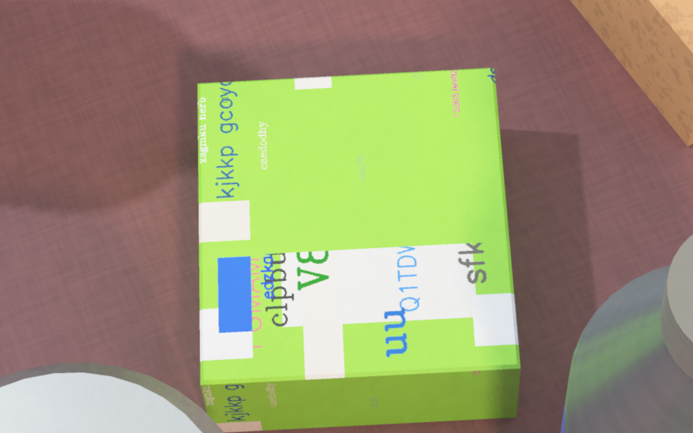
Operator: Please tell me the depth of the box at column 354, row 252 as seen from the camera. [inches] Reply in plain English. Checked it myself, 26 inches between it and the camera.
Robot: 26 inches from the camera.
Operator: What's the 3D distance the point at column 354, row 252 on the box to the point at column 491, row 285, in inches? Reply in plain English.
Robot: I get 1.7 inches.
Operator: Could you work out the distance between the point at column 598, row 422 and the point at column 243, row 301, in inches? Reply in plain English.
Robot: I get 6.4 inches.
